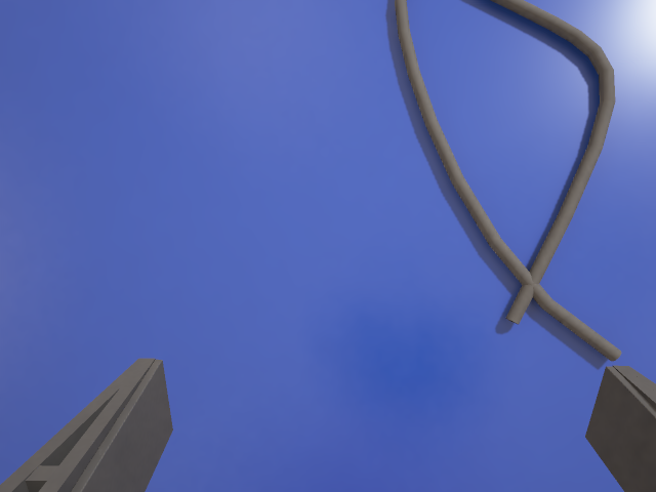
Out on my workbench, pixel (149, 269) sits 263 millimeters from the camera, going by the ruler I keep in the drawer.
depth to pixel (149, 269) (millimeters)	263
